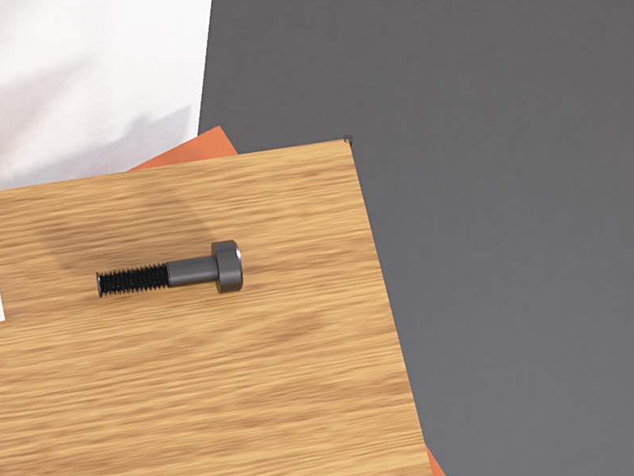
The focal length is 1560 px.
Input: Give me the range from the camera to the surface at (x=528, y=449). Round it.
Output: around 2.46 meters
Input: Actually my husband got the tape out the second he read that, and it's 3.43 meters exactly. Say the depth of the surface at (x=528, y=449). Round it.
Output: 3.43 meters
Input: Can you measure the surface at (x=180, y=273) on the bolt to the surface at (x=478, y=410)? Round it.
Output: around 1.99 meters
